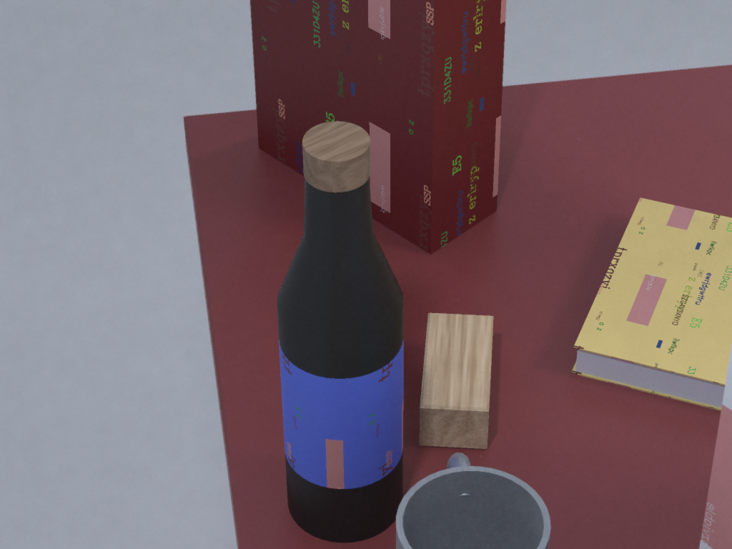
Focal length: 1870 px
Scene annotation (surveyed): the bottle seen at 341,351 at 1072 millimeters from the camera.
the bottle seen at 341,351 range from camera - 1072 millimeters
